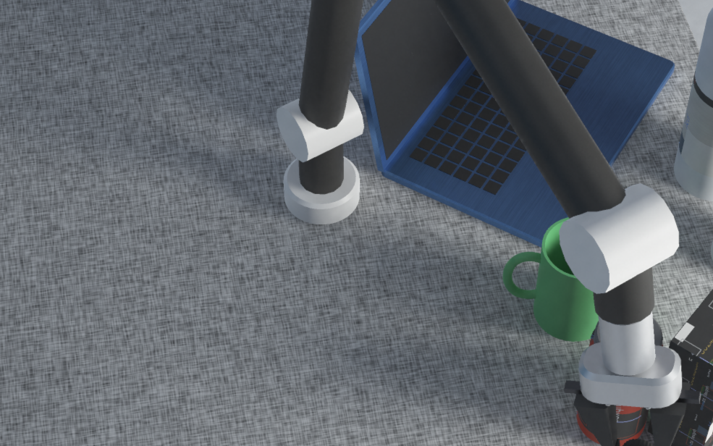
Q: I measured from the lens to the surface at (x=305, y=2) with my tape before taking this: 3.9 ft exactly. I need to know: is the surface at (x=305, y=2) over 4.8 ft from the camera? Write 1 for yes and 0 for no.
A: 0
